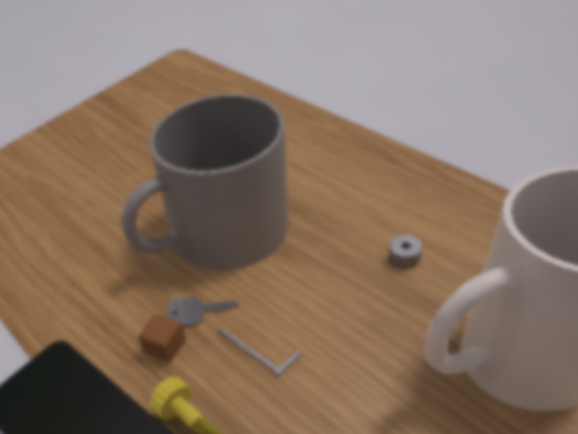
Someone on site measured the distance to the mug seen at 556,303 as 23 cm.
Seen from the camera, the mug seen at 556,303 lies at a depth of 23 cm.
